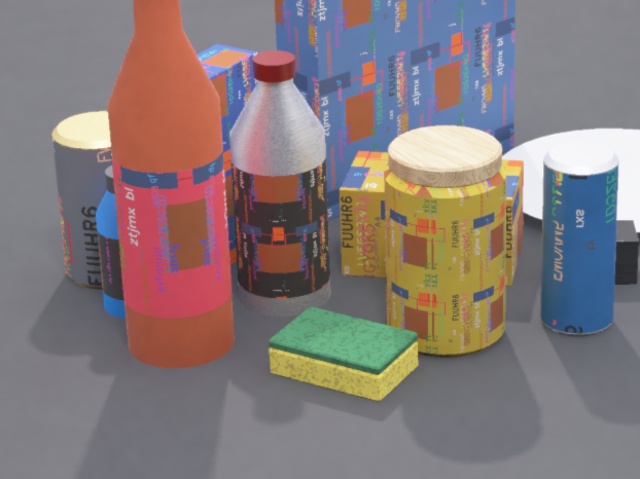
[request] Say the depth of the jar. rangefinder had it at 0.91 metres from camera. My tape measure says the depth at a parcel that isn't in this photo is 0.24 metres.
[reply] Depth: 0.91 metres.
